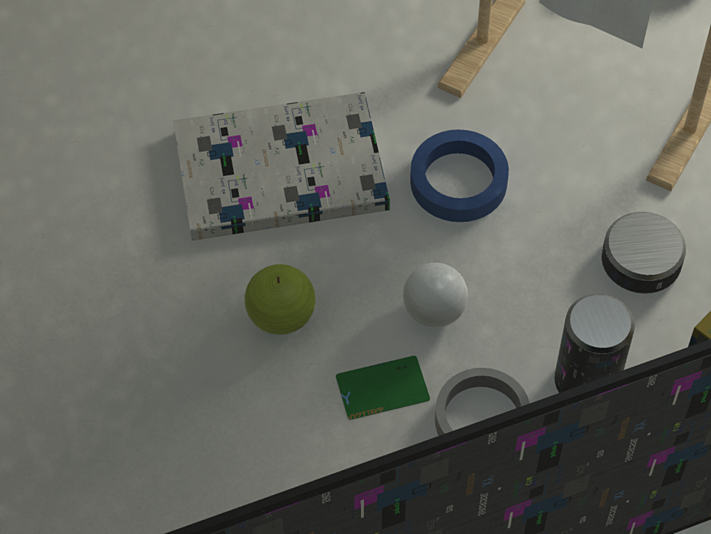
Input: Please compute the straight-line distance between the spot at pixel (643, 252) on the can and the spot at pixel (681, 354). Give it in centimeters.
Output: around 54 cm
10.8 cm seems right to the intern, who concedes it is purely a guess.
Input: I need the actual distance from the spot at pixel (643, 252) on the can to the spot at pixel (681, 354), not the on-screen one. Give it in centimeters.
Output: around 54 cm
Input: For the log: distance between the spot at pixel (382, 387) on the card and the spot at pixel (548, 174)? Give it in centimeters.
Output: around 32.1 cm
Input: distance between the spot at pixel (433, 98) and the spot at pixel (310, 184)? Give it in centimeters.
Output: around 19.1 cm
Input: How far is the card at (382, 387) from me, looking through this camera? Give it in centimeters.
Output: around 172 cm
